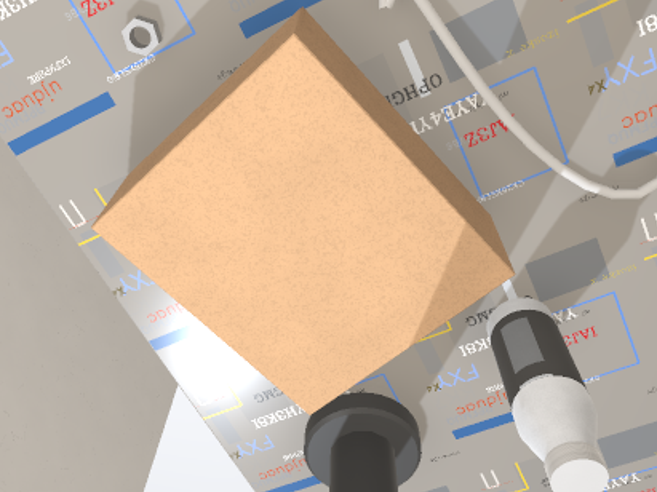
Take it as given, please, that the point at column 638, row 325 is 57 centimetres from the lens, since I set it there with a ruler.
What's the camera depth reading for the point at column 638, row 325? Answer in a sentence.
It's 57 centimetres.

